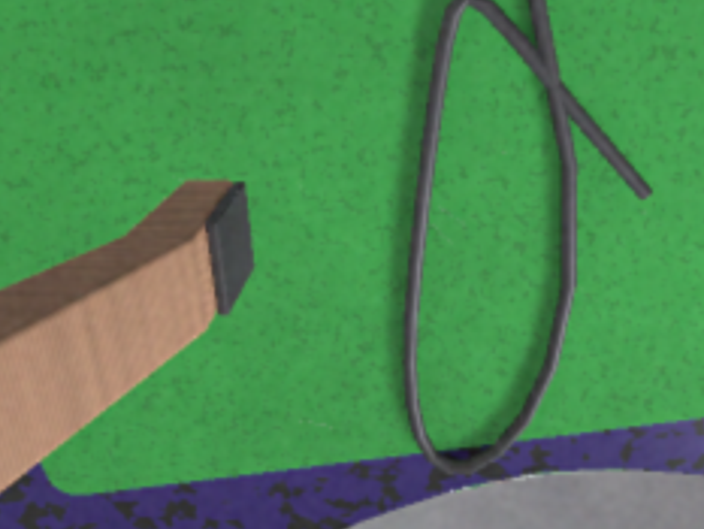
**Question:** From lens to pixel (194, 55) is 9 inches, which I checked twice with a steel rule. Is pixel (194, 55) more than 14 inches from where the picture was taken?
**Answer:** nope

